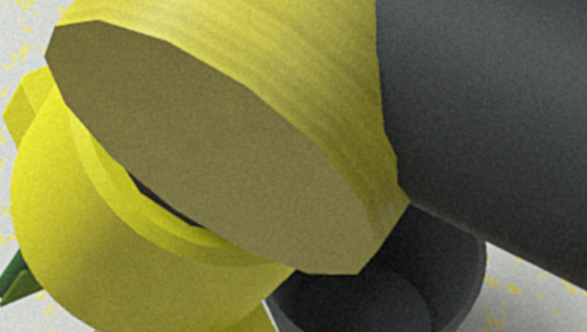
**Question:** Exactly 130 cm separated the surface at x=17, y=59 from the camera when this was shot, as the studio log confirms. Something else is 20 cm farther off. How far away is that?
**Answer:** 150 cm

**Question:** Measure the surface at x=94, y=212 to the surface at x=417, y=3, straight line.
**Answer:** Roughly 15.8 cm

